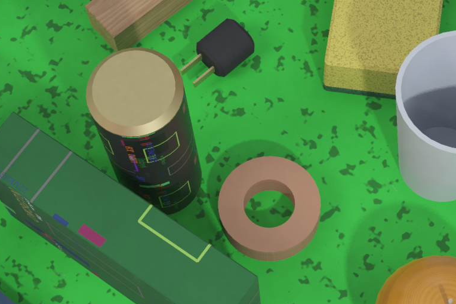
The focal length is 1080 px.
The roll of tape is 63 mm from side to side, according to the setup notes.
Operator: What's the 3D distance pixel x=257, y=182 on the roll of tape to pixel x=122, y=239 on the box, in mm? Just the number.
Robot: 122
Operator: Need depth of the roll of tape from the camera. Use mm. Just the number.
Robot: 680
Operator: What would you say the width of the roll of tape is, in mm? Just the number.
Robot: 63
